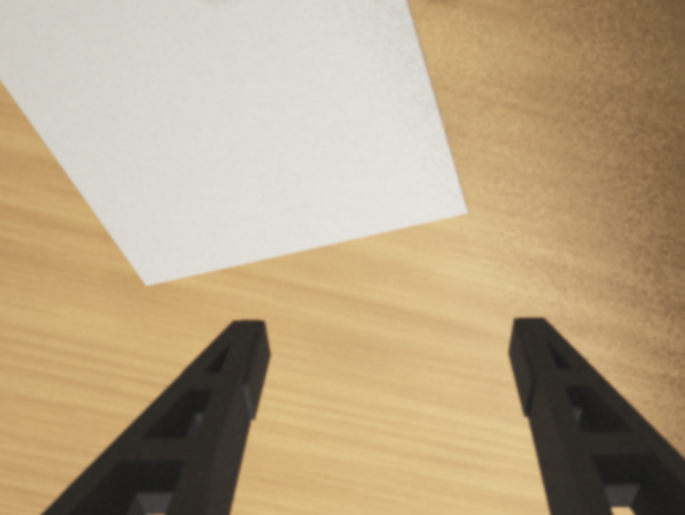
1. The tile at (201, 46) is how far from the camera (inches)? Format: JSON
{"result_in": 5.4}
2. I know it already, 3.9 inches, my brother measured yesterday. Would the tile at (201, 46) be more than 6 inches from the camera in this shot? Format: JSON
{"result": false}
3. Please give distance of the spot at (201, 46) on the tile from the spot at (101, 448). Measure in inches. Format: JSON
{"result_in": 5.6}
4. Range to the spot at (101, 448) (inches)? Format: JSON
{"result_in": 7.3}
